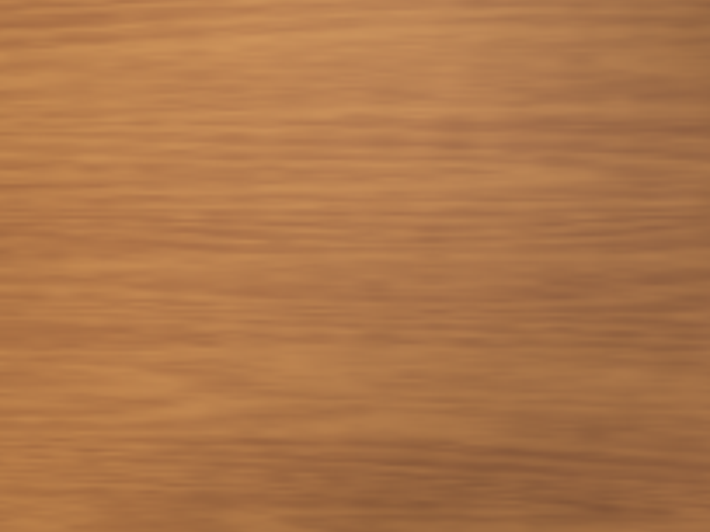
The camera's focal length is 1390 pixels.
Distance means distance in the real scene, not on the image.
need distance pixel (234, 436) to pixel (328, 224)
112 mm.
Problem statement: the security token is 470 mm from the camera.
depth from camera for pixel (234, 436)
627 mm.
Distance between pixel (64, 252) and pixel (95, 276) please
17 mm.
